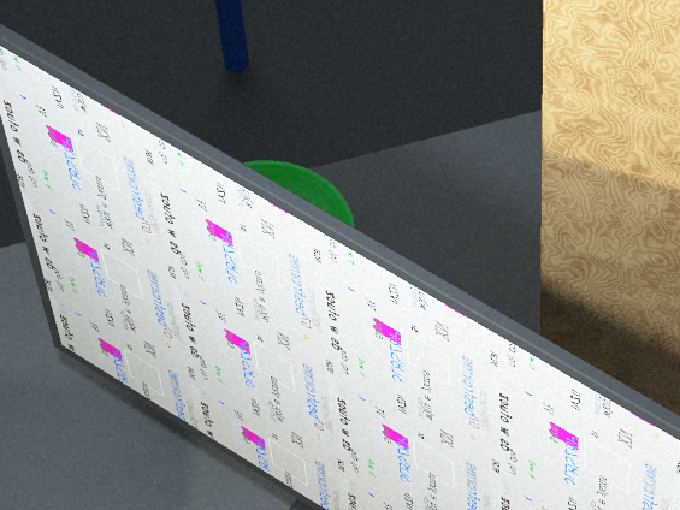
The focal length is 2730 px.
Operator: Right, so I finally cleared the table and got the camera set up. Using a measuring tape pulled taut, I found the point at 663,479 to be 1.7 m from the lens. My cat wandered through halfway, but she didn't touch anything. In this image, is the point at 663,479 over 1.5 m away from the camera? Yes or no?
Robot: yes
